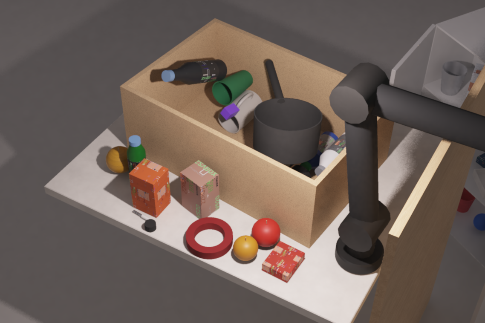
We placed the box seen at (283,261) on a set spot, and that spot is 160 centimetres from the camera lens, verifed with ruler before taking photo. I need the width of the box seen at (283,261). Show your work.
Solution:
Depth = 160.0 cm (your figure)
Edges: (269, 254), (297, 268)
Size in the image = √((297 - 269)² + (268 - 254)²) = 31 px
Focal length ≈ 750 px
Real size = depth × size in the image / focal length = 160.0 × 31 / 750 = 6.6 cm
